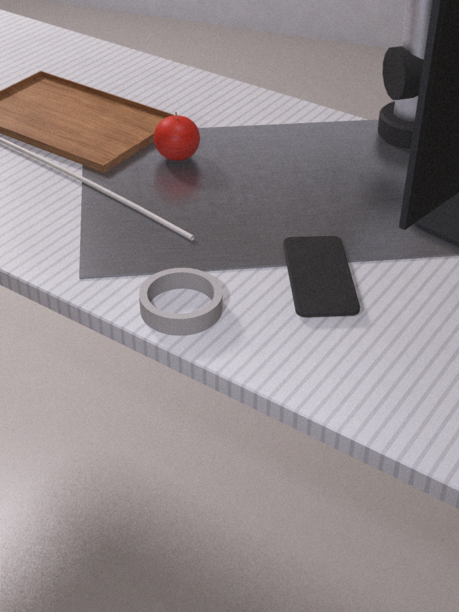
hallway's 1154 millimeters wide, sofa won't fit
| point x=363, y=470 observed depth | 2053 millimeters. |
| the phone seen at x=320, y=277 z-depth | 1056 millimeters. |
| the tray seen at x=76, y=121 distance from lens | 1371 millimeters. |
